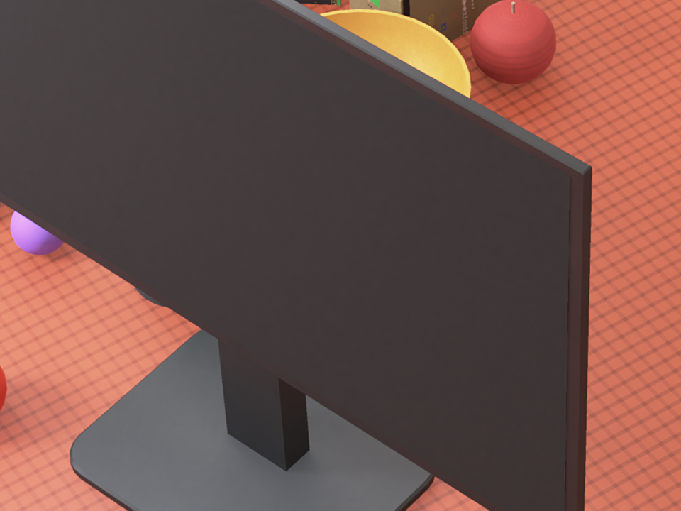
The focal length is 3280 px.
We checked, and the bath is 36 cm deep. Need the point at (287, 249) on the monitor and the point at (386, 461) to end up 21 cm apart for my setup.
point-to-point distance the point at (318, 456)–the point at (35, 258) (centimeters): 30
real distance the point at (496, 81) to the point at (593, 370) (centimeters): 30
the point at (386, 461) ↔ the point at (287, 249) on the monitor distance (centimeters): 26
